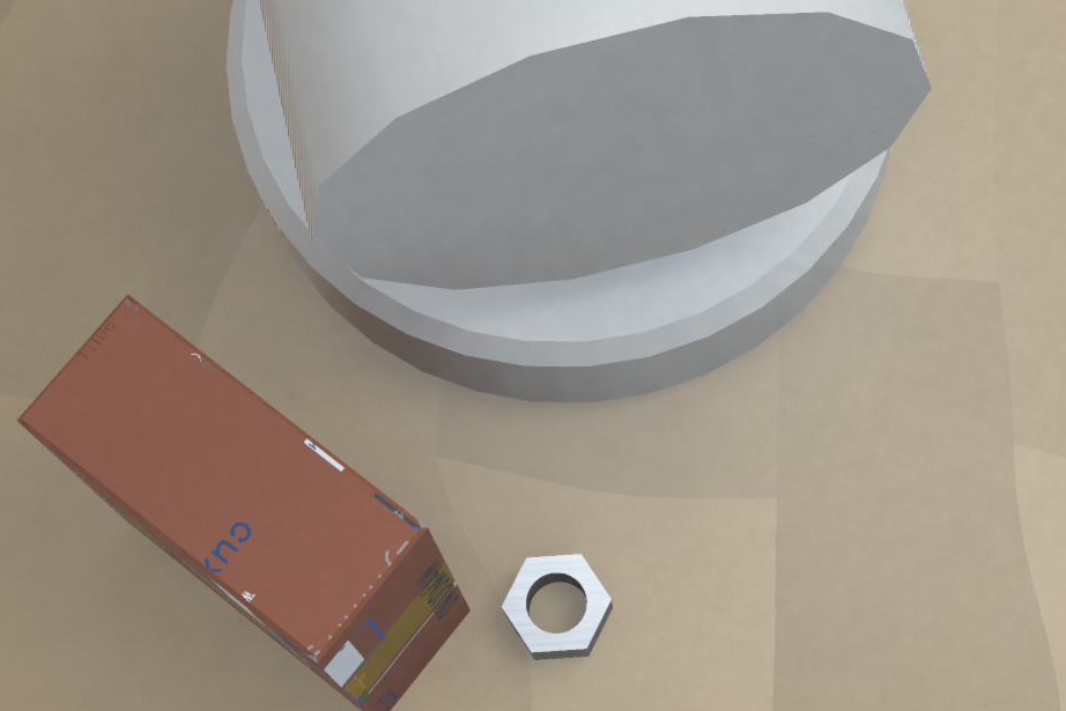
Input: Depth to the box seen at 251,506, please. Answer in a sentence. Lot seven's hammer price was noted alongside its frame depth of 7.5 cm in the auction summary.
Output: Seen from the camera, the box seen at 251,506 lies at a depth of 39.5 cm.
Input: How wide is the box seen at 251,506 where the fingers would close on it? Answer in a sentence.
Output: In reality, the box seen at 251,506 is 3.1 cm wide.
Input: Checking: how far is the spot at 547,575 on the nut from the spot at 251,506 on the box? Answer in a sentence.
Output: Measured point to point, the spot at 547,575 on the nut and the spot at 251,506 on the box are 8.7 cm apart.
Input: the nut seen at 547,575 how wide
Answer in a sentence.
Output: The true width of the nut seen at 547,575 is 2.2 cm.
